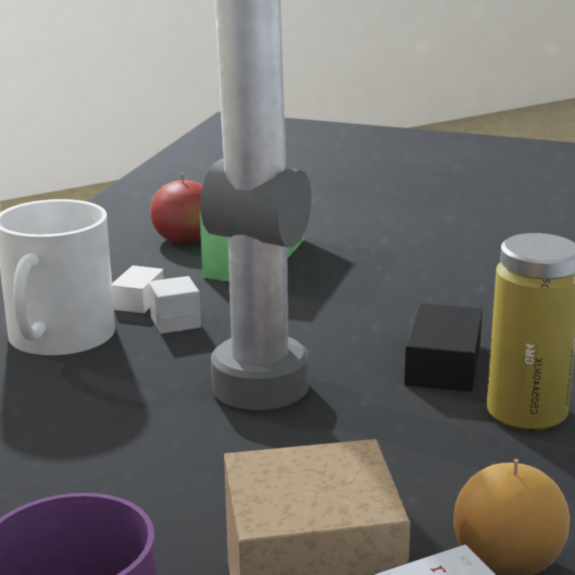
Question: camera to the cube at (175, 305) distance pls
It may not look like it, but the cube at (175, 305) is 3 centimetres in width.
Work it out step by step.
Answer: Real size = 3.0 cm (from the question)
Endpoints: (150, 308), (199, 301)
Size in the image = √((199 − 150)² + (308 − 301)²) = 49 px
Focal length ≈ 1130 px
Depth = focal length × real size ÷ size in the image = 1130 × 3.0 ÷ 49 = 69.2 cm
